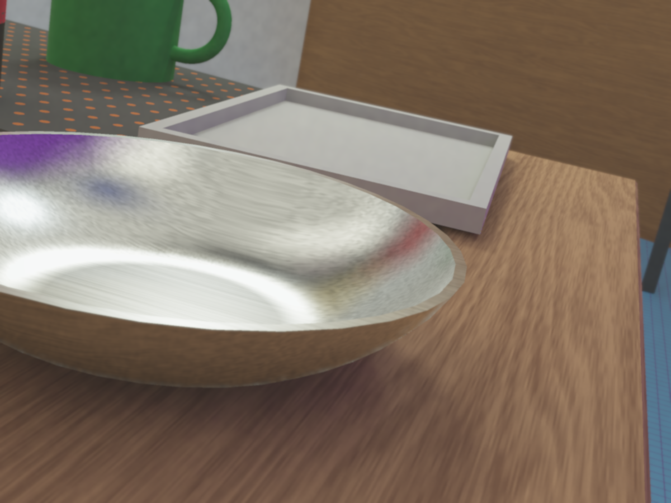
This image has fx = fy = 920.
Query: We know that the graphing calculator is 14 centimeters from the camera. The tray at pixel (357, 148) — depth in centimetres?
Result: 50.2 cm.
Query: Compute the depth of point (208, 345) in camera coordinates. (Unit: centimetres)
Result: 17.4 cm.
